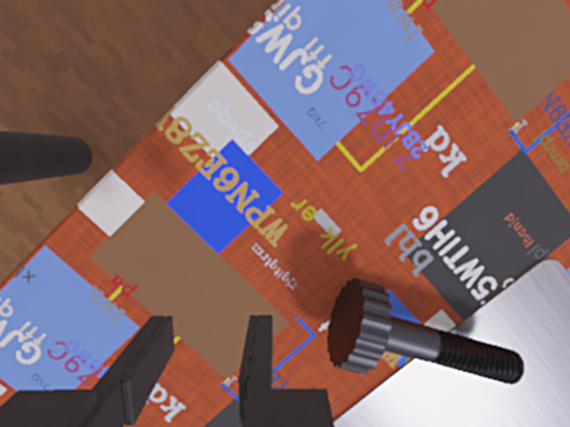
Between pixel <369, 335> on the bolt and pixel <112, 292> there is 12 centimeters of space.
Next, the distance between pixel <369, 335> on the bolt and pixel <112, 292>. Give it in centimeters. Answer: 12
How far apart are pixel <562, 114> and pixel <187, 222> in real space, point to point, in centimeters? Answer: 18.1
